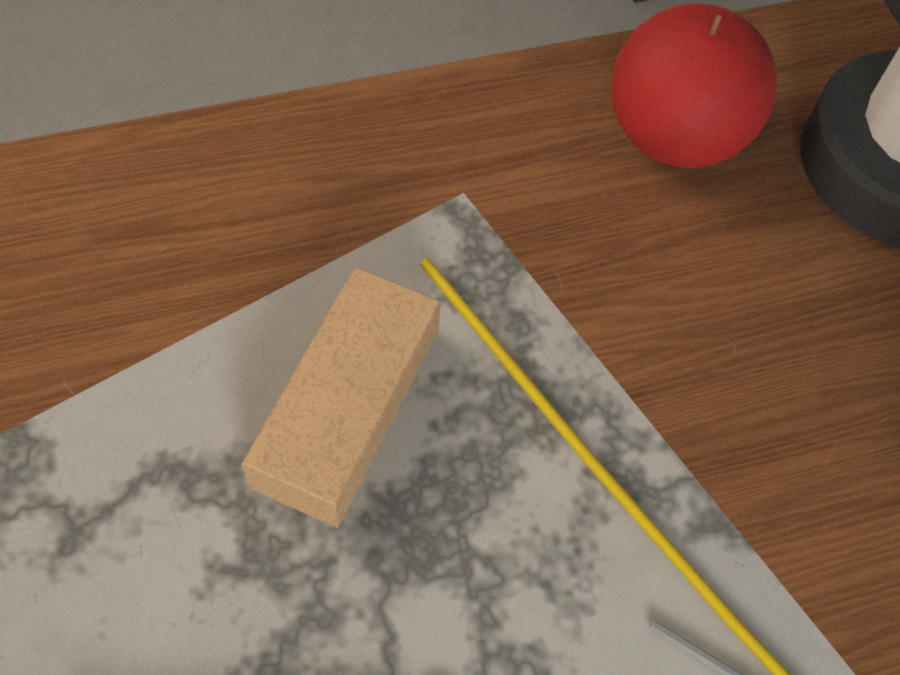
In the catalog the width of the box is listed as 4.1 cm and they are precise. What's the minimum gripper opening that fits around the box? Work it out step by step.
Real size ≈ 4.1 cm (from the question)
No estimate is needed, so the answer is 4.1 cm.
